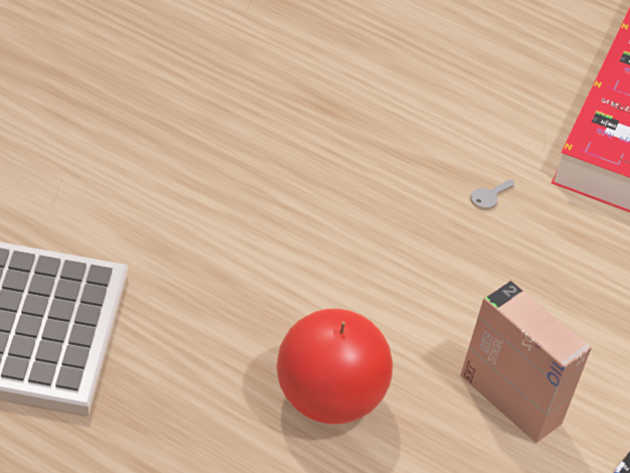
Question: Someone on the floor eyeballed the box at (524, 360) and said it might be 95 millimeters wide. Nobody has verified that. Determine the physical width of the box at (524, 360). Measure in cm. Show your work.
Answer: Distance from the camera ≈ 115.2 cm
Endpoints: (476, 322), (570, 401)
Apparent span = sqrt((570 - 476)^2 + (401 - 322)^2) = 123 px
Focal length ≈ 1700 px
Physical span = distance from the camera * apparent span / focal length = 115.2 * 123 / 1700 = 8.3 cm
